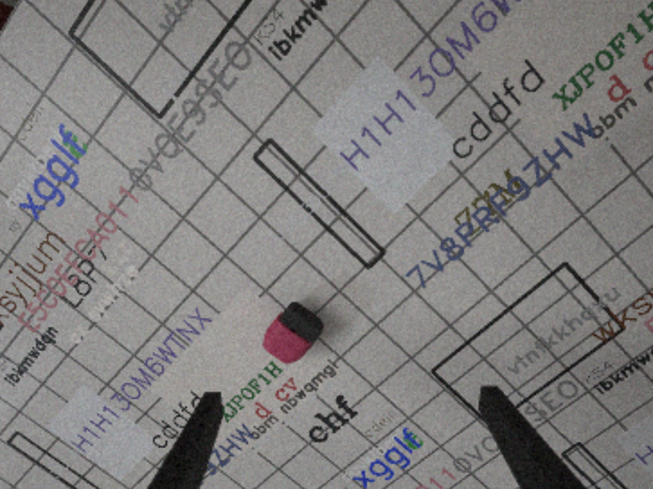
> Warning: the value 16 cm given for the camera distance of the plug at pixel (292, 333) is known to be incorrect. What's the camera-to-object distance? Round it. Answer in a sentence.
I'd estimate 19 cm.
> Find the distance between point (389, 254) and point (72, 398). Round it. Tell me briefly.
Around 20 cm, point to point.
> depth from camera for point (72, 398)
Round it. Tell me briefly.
23 cm.
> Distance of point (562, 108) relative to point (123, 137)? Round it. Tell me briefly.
20 cm or so.
